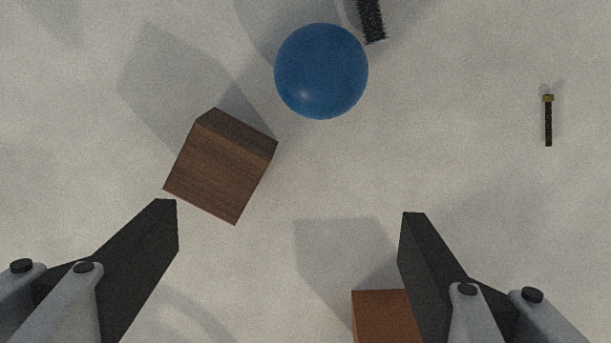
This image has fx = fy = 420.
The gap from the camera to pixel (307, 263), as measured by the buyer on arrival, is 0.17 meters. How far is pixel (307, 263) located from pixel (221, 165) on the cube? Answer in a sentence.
It comes to 0.062 meters.
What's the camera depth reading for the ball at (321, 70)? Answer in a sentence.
The depth is 0.118 meters.
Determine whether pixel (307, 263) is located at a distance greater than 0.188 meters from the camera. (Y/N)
N
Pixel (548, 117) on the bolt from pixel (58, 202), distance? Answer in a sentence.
I get 0.185 meters.
